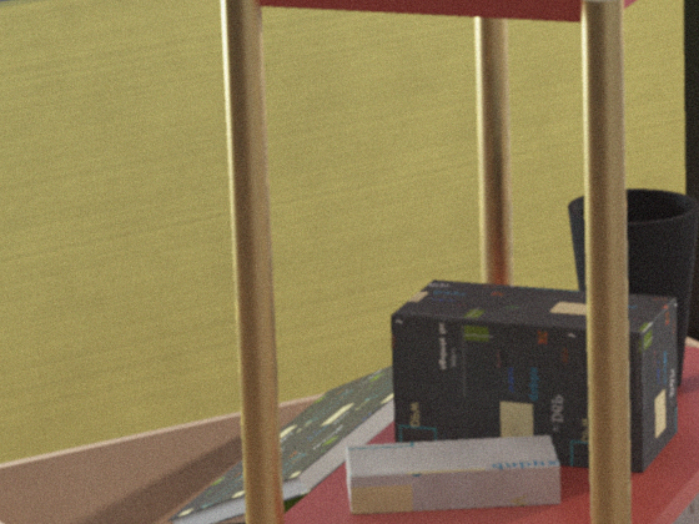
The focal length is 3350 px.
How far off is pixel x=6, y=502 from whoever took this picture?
2.32 m

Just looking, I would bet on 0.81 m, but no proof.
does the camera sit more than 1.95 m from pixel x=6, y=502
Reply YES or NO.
YES

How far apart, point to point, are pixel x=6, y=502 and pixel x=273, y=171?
0.5 m

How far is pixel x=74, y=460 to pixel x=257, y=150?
0.83 m

